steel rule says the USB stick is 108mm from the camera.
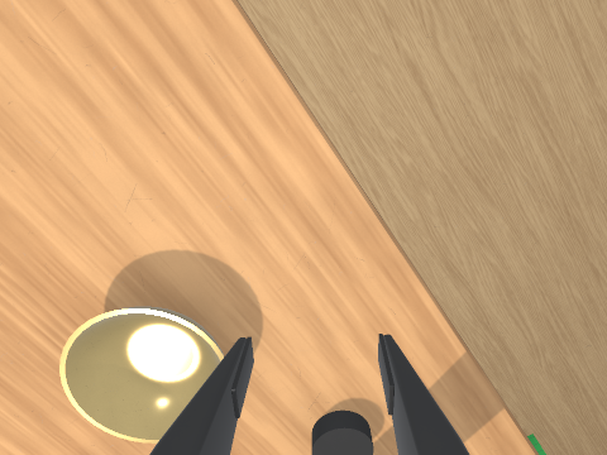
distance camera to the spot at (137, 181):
213mm
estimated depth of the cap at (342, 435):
252mm
